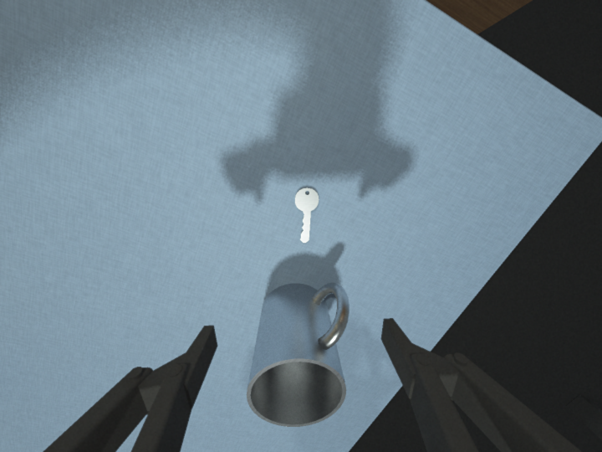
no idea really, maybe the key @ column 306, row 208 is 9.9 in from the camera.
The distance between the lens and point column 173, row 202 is 7.9 in.
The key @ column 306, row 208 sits 8 in from the camera.
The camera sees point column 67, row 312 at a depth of 9.3 in.
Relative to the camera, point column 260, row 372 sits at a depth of 6 in.
